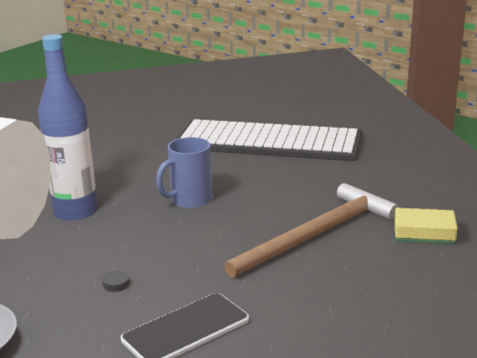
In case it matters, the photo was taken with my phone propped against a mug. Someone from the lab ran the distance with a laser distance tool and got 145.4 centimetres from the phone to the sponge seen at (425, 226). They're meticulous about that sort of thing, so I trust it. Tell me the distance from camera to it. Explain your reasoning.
Depth = 145.4 cm (your figure)
No estimate is needed, so the answer is 145.4 cm.
